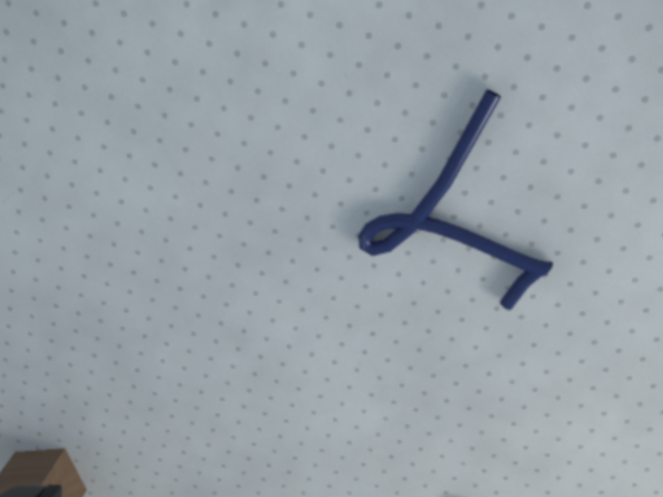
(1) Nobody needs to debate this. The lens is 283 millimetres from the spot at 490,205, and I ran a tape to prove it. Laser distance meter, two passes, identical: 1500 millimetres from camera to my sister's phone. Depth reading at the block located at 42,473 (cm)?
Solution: 37.1
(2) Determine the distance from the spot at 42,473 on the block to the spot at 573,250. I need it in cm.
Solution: 29.8
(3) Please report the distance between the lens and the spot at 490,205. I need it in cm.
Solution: 28.3
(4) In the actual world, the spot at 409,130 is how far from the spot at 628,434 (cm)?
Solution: 18.4
